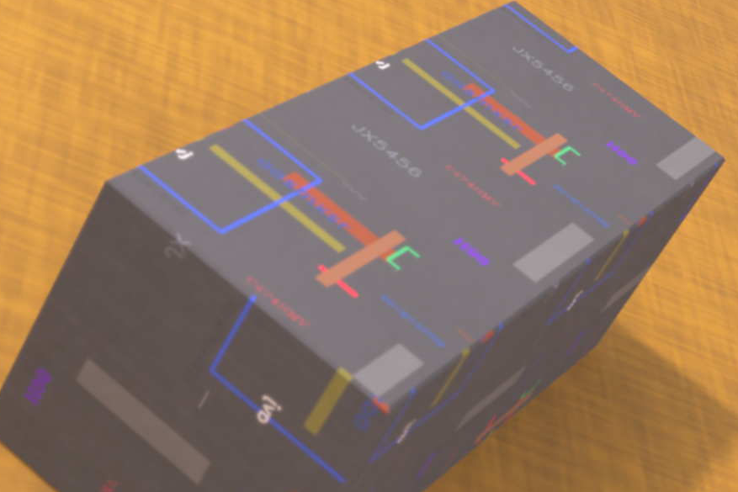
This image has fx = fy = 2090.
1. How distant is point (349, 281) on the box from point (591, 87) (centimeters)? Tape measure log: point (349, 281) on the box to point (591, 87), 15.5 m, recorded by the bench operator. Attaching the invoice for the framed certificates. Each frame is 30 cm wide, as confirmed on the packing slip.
It looks closer to 15.5 cm, so I'd double-check that 15.5 m.
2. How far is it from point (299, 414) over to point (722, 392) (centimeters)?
23.8 cm
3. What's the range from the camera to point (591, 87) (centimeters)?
56.6 cm
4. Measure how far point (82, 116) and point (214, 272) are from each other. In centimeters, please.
17.2 cm
